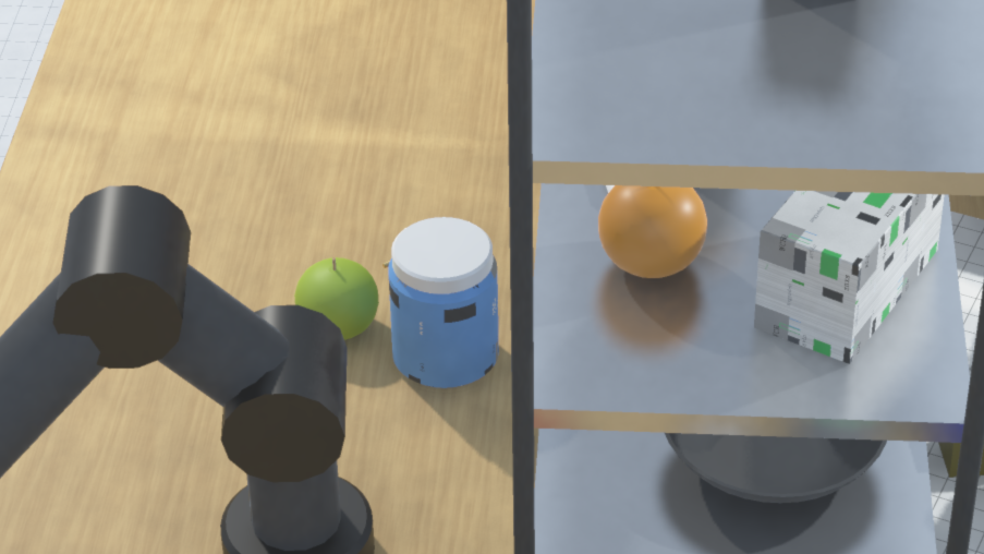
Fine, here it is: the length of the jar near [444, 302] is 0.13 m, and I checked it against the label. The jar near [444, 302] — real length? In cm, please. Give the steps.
True size ≈ 13.0 cm (given)
Answer: 13.0 cm
